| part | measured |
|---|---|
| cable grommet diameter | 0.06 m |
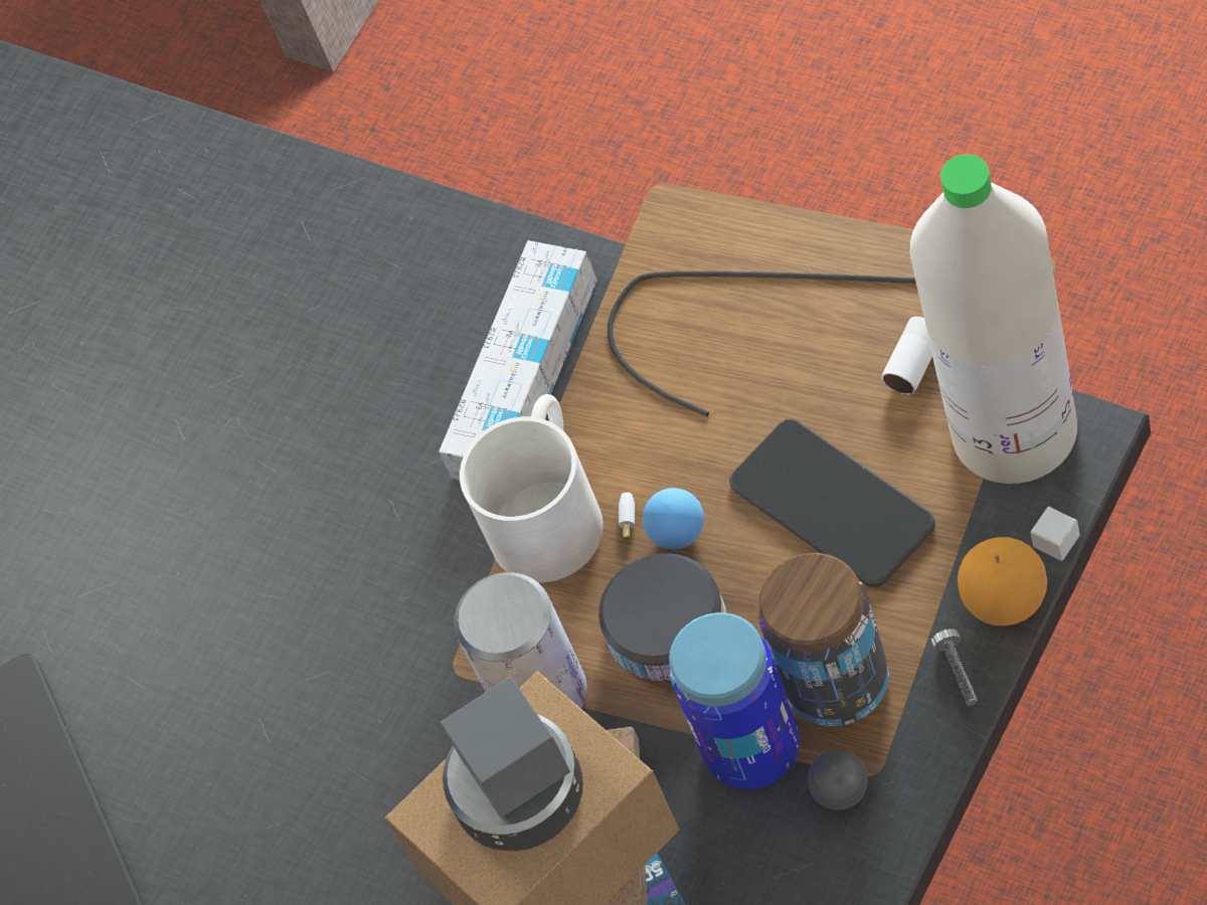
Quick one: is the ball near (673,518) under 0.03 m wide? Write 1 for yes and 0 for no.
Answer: 0
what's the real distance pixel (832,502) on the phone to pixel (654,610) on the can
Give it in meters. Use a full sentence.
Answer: As the crow flies, pixel (832,502) on the phone to pixel (654,610) on the can is 0.15 m.
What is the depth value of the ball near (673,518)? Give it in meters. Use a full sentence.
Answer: The distance from the camera to the ball near (673,518) is 2.29 m.
